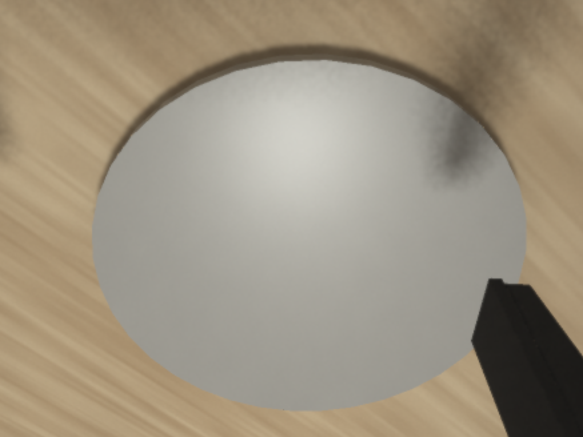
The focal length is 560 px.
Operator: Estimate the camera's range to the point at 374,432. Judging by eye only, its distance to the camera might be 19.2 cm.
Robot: ~16.7 cm
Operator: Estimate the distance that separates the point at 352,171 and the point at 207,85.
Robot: ~3.4 cm
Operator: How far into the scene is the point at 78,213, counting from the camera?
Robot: ~12.5 cm
